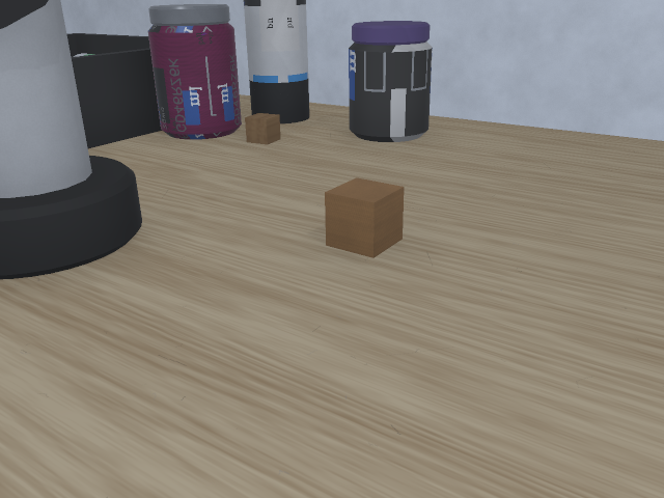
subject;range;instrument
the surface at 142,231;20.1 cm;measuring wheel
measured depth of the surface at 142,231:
20.1 cm
